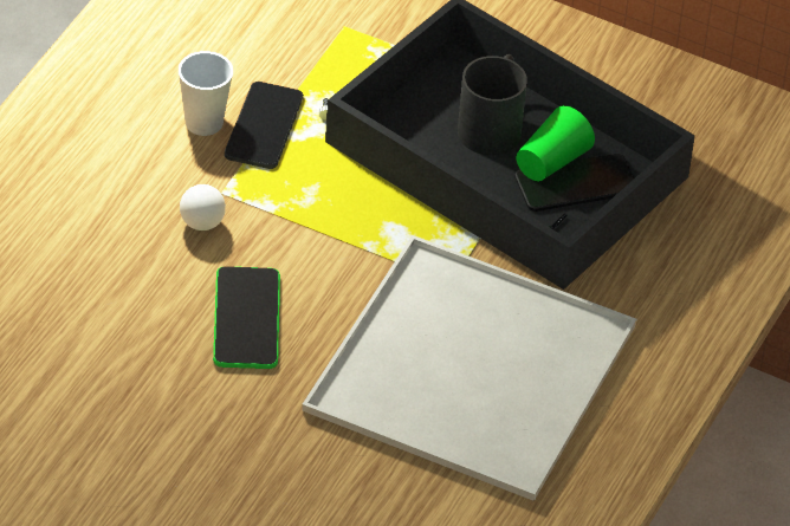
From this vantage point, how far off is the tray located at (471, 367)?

roughly 4.83 meters

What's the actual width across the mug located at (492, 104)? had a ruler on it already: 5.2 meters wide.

5.2 meters can't be right. It looks like about 0.08 meters.

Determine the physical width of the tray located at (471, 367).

roughly 0.3 meters

